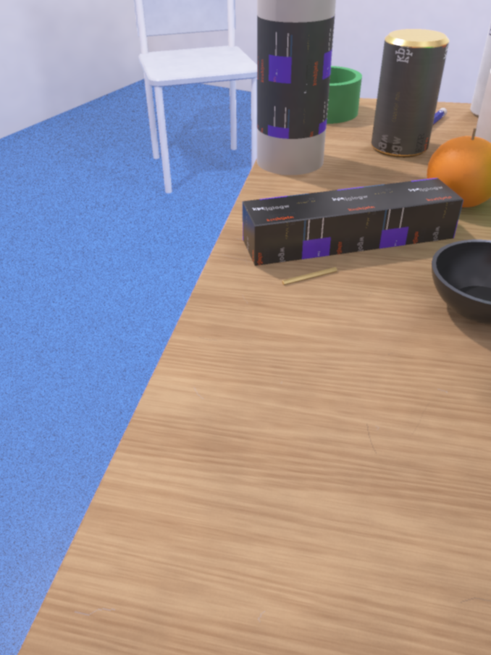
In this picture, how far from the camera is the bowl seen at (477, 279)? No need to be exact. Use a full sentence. The depth of the bowl seen at (477, 279) is 45 cm.
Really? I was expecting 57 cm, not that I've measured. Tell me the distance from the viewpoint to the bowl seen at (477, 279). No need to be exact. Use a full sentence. Seen from the camera, the bowl seen at (477, 279) lies at a depth of 45 cm.
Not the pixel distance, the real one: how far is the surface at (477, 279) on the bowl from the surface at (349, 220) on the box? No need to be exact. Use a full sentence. The 3D distance between the surface at (477, 279) on the bowl and the surface at (349, 220) on the box comes to 11 cm.
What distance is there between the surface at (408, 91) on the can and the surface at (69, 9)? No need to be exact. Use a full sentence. Between the surface at (408, 91) on the can and the surface at (69, 9), the distance is 306 cm.
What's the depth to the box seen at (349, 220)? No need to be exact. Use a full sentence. In camera coordinates, the box seen at (349, 220) has a depth of 48 cm.
